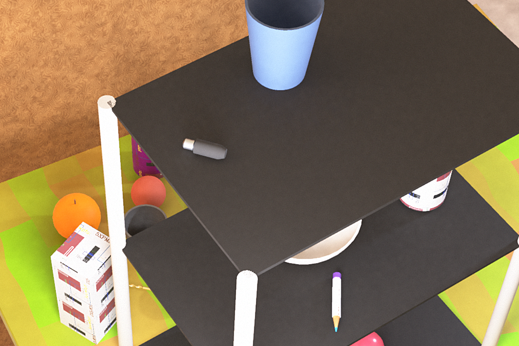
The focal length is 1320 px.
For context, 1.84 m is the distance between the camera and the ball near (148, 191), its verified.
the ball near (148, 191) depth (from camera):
1.84 m
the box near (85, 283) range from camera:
1.63 m
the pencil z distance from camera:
1.48 m
